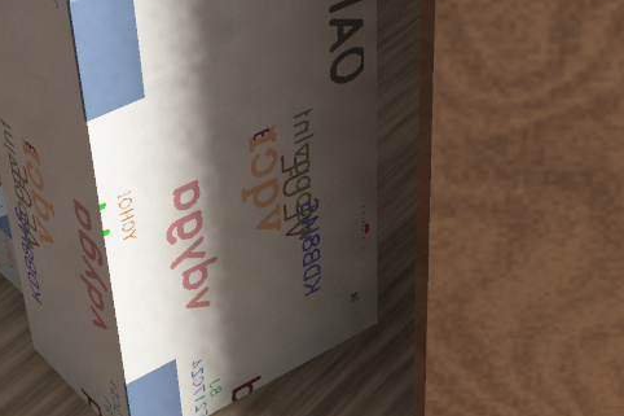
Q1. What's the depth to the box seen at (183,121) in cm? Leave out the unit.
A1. 40.7

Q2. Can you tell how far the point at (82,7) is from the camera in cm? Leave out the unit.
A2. 36.8

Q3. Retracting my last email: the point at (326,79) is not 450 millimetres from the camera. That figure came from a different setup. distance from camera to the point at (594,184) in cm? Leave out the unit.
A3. 38.9

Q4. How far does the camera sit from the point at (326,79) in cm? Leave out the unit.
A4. 43.6

